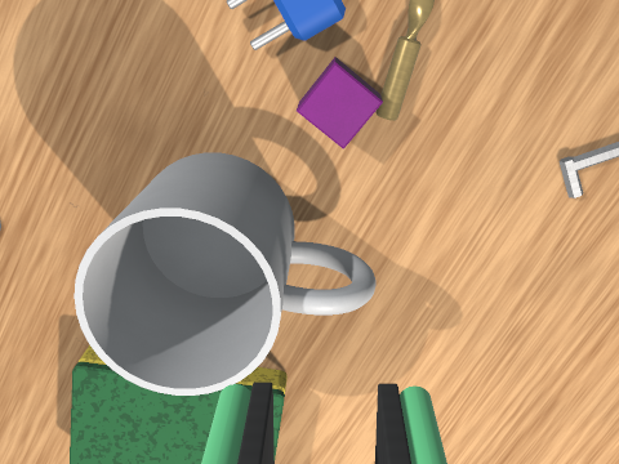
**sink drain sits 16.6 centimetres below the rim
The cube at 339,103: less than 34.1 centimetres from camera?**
Yes

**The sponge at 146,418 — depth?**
33.9 centimetres.

